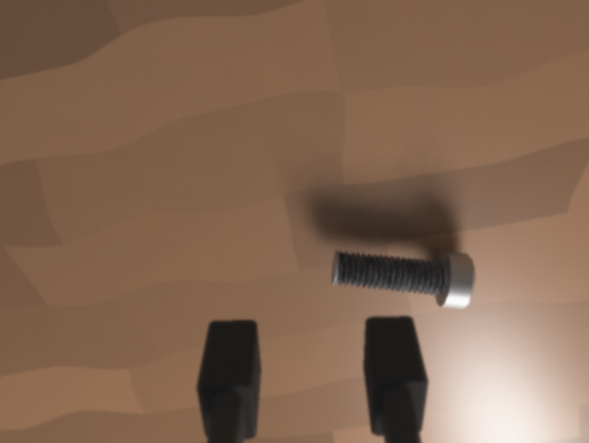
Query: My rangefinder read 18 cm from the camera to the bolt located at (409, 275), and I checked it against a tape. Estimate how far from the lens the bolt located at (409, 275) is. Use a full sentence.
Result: The bolt located at (409, 275) sits 18 cm from the camera.
